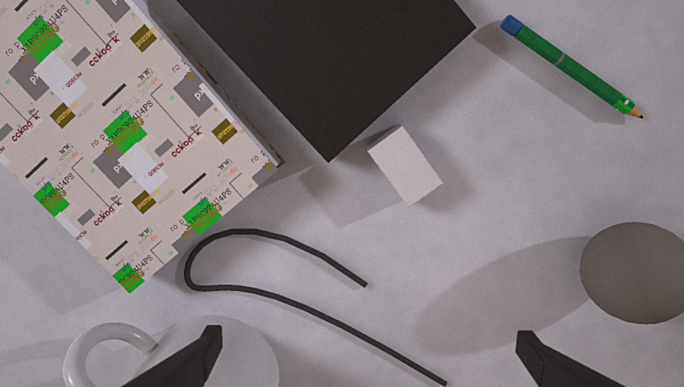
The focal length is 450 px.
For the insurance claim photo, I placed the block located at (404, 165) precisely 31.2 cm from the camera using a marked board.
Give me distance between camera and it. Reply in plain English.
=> 31.2 cm, going by the figure you gave.
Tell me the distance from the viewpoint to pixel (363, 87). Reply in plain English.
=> The camera is 29.8 cm from pixel (363, 87).
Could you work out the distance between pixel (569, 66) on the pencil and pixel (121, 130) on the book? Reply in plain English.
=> It comes to 31 cm.
